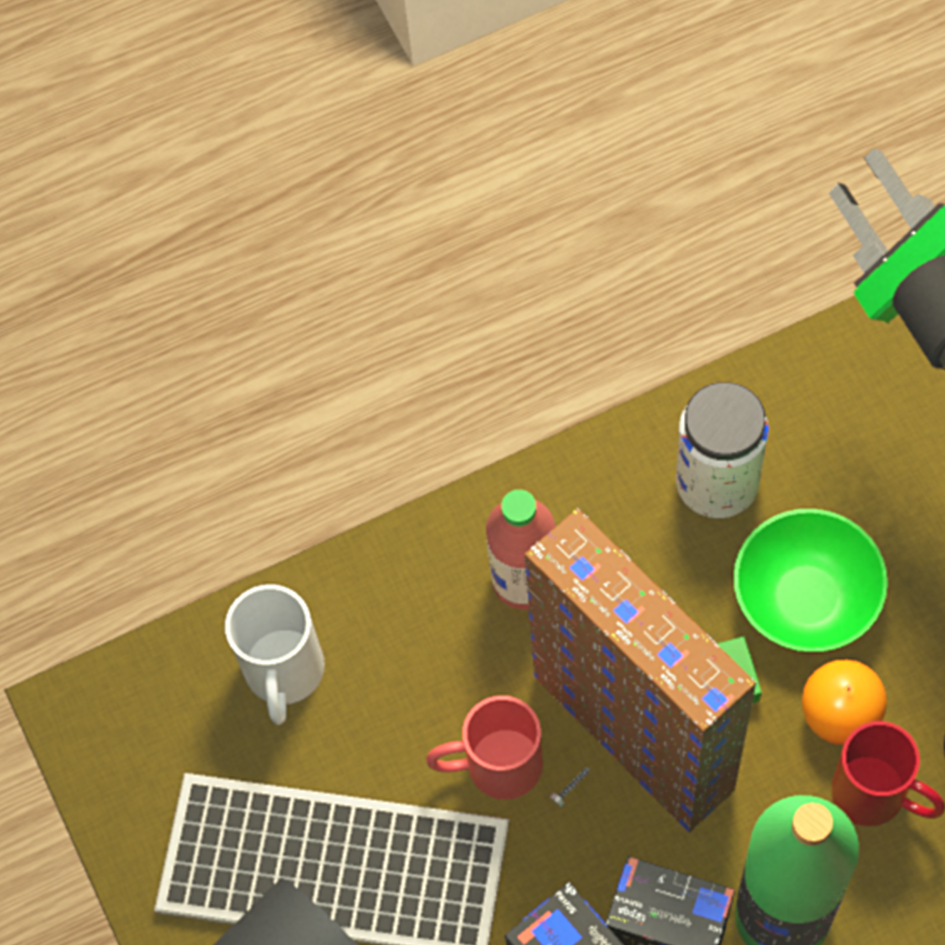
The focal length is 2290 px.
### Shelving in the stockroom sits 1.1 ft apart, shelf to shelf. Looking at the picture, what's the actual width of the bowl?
around 0.5 ft

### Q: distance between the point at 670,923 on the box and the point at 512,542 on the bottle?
around 1.2 ft

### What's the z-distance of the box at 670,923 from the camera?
around 6.3 ft

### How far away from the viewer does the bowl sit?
around 7.2 ft

